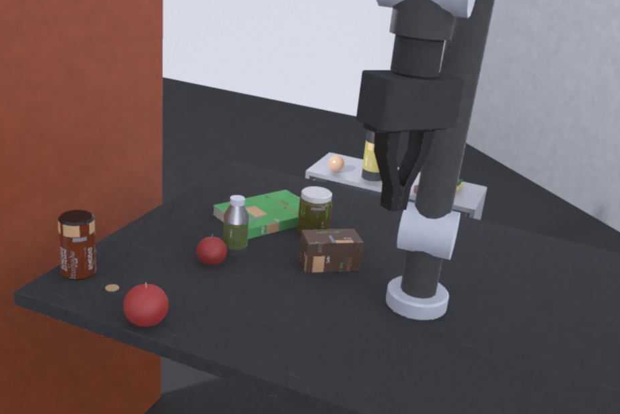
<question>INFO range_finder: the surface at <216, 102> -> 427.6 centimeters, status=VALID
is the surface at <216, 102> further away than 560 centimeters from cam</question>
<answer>no</answer>
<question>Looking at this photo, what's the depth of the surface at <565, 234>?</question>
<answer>294.7 centimeters</answer>
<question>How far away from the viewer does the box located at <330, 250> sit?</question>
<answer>104.8 centimeters</answer>
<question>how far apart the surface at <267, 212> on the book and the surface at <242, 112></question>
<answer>301.6 centimeters</answer>
